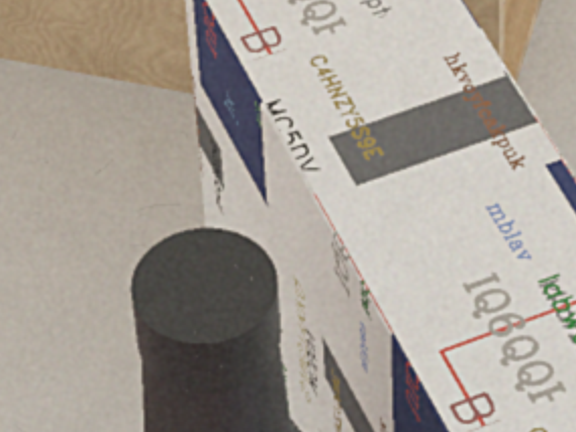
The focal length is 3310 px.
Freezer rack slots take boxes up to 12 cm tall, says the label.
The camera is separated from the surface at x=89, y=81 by 102 cm.
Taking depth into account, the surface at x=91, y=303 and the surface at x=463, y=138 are 20 cm apart.
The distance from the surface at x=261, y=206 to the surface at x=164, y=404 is 16 cm.
